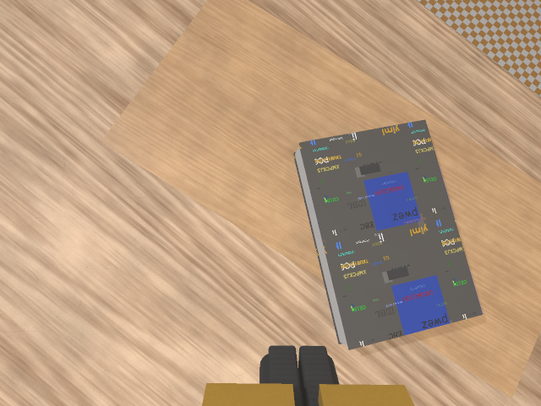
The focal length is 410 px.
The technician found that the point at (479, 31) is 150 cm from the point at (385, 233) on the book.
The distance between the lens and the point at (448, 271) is 47.3 cm.
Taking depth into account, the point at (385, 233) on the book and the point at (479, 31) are 150 cm apart.
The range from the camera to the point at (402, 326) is 45.6 cm.
